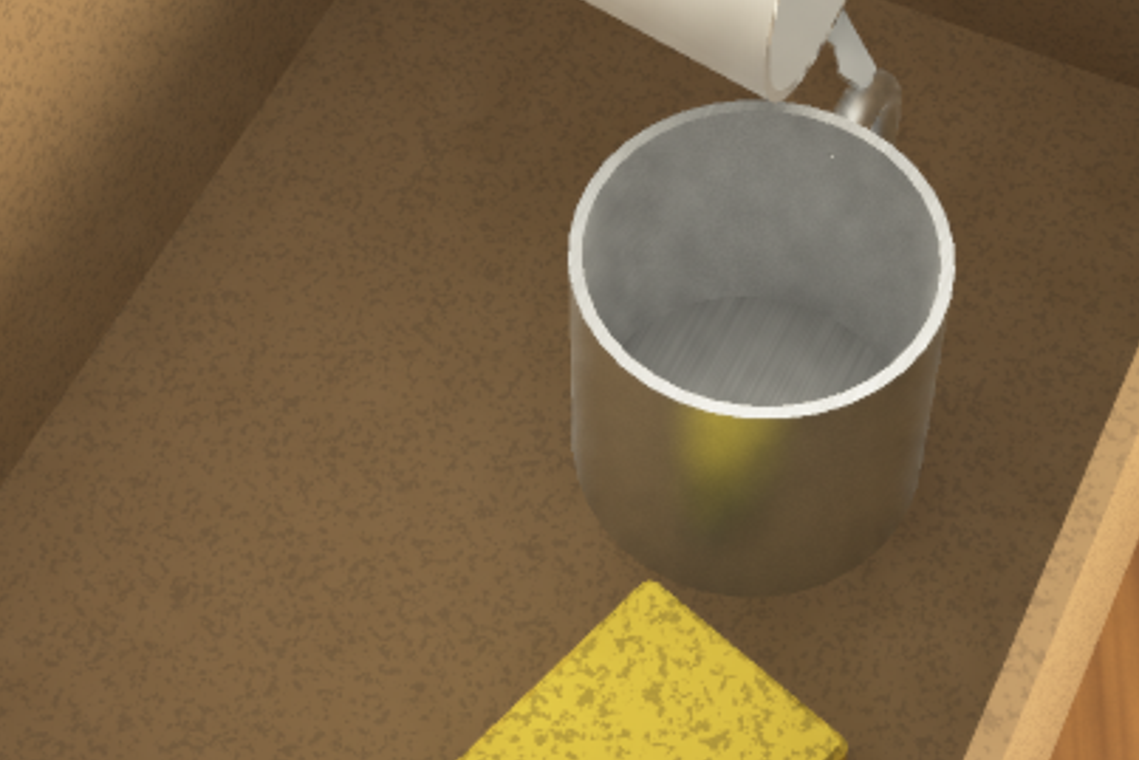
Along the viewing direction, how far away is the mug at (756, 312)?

Estimated at 27.6 inches.

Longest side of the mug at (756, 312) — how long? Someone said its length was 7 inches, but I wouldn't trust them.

4.5 inches, roughly.

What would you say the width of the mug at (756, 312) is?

Something like 3.2 inches.

